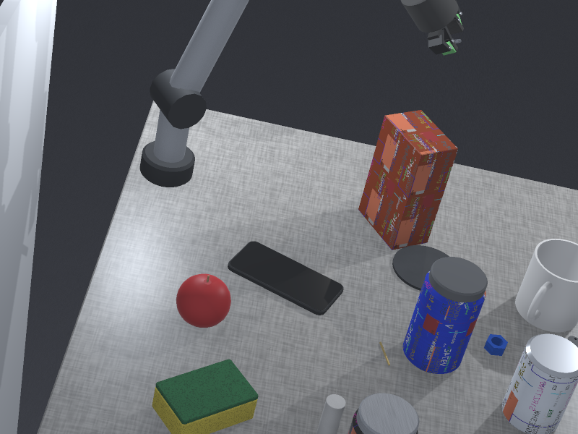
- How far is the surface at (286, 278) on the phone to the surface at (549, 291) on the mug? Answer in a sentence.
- I'd say 35 cm.
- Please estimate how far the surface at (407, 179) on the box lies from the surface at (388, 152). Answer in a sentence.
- That's roughly 5 cm.
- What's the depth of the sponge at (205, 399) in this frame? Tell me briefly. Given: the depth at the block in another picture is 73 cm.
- Approximately 151 cm.
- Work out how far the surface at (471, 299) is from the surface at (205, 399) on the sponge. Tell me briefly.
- About 35 cm apart.
